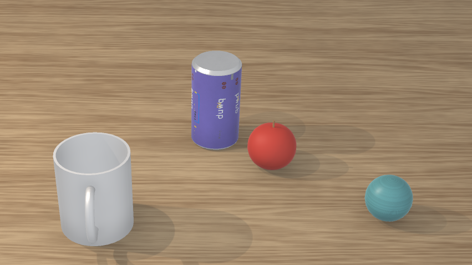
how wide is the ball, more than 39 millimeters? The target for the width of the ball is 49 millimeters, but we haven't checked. Yep.
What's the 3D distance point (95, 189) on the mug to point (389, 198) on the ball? Roughly 342 millimeters.
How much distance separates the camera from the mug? Roughly 861 millimeters.
